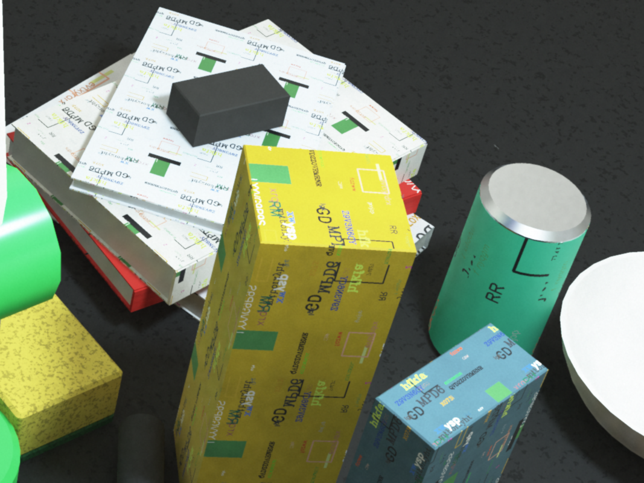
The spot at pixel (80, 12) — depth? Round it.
Approx. 48 inches.
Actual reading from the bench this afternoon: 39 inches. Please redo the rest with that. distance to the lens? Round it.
39 inches.
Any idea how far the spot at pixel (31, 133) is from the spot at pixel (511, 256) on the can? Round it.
Approx. 9 inches.
